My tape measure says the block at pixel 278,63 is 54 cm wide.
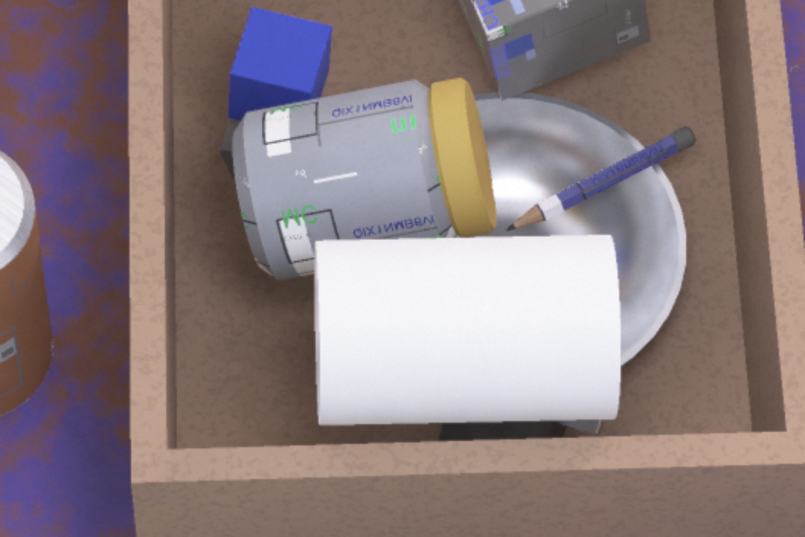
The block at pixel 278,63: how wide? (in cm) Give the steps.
54 cm can't be right, so I'll go by the picture.
Distance ≈ 179.6 cm
Edges: (234, 61), (323, 82)
Size in the image = √((323 - 234)² + (82 - 61)²) = 91 px
Focal length ≈ 4460 px
True size = distance × size in the image / focal length = 179.6 × 91 / 4460 = 3.7 cm
